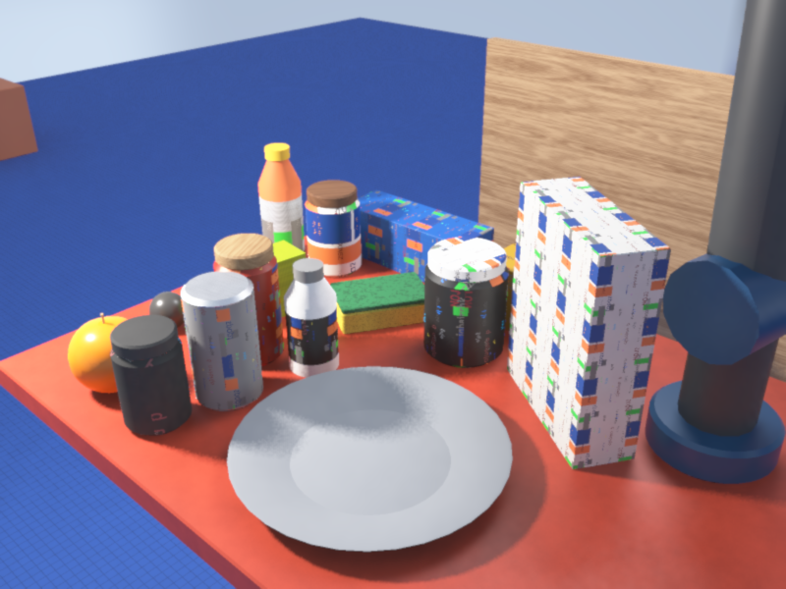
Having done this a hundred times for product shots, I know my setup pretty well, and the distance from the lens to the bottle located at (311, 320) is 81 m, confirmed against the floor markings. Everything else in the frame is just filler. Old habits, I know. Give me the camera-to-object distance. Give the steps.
81 m can't be right, so I'll go by the picture.
Actual span ≈ 11.9 cm
Endpoints: (307, 258), (315, 374)
Span in the image = √((315 − 307)² + (374 − 258)²) = 116 px
Focal length ≈ 810 px
Distance = focal length × actual span ÷ span in the image = 810 × 11.9 ÷ 116 = 83.1 cm
